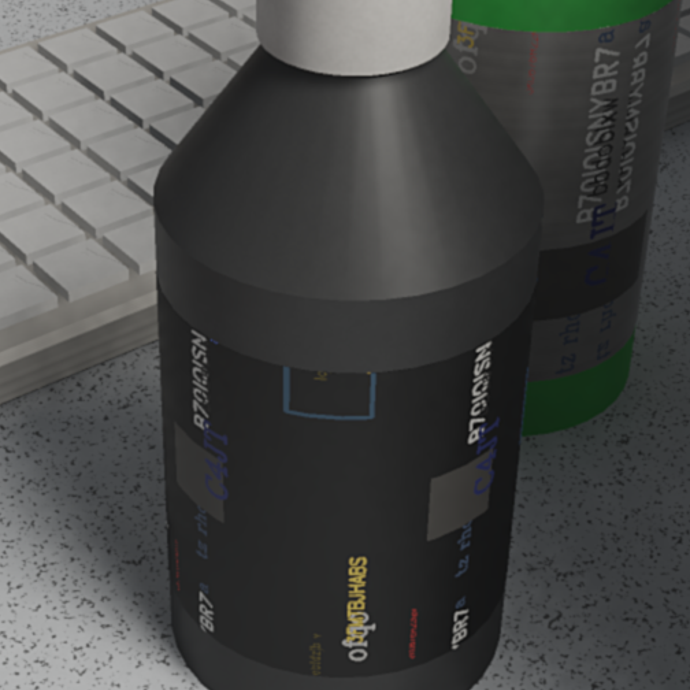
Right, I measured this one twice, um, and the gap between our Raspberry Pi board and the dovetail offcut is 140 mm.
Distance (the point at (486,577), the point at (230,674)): 50 mm
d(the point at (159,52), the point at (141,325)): 118 mm
